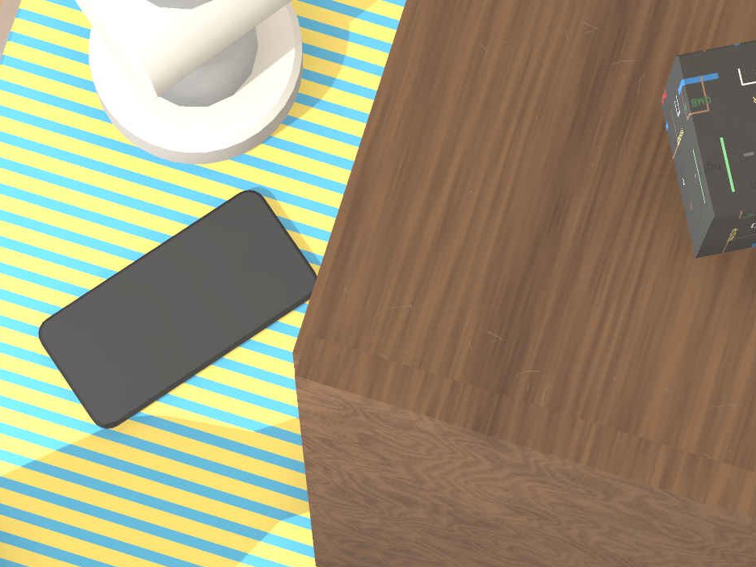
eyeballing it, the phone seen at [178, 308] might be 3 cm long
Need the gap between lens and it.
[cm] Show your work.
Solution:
True size ~ 15.0 cm
Endpoints: (67, 381), (289, 235)
Size in pixels = sqrt((289 - 67)**2 + (381 - 235)**2) = 266 px
Focal length ~ 3390 px
Depth = focal length * true size / size in pixels = 3390 * 15.0 / 266 = 191.2 cm
